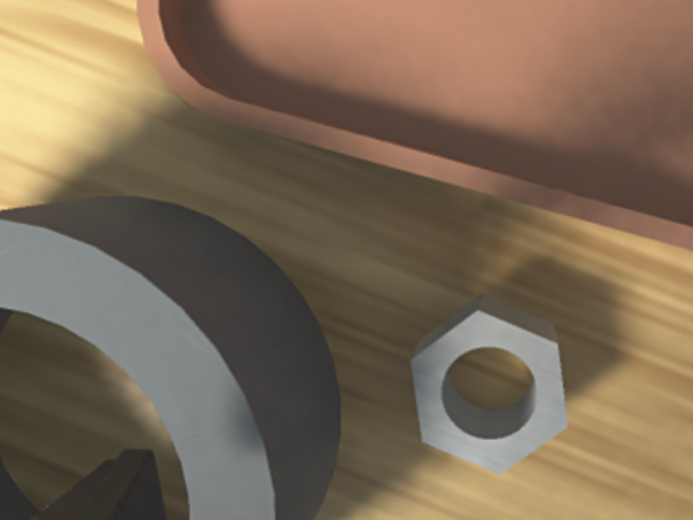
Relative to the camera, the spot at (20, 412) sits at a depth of 20 cm.
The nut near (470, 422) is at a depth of 16 cm.
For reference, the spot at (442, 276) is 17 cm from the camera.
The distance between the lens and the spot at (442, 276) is 17 cm.
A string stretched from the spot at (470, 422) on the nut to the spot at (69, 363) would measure 10 cm.
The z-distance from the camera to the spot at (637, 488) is 17 cm.
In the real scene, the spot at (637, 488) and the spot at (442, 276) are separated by 7 cm, point to point.
